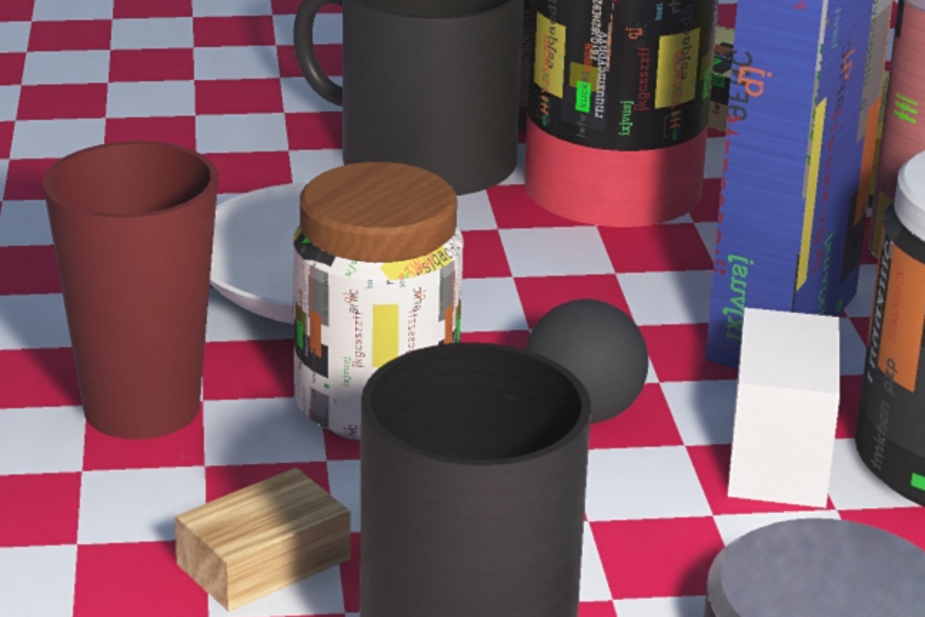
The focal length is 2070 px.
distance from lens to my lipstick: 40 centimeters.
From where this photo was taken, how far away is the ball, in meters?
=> 0.807 m
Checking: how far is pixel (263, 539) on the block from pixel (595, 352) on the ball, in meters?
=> 0.16 m
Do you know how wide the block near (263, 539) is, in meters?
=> 0.039 m
